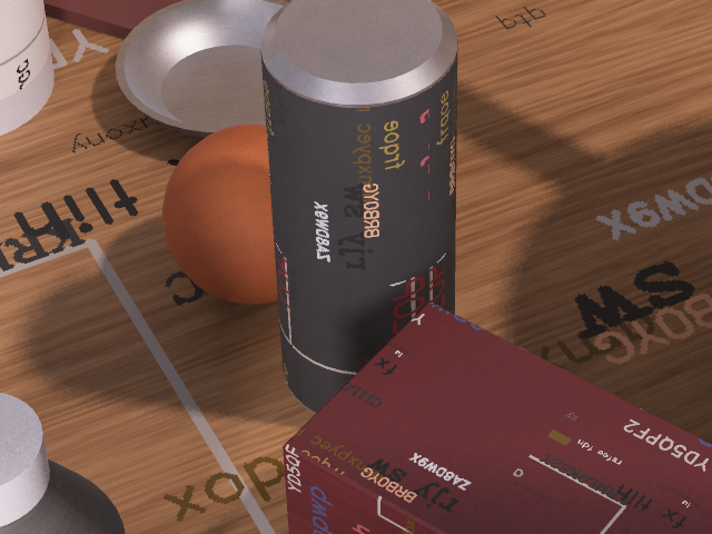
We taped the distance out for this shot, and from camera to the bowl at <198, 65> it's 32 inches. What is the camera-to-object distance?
32 inches
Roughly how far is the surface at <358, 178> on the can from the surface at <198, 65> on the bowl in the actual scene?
8.6 inches
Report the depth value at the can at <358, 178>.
24 inches
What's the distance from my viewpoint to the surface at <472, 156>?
30.7 inches
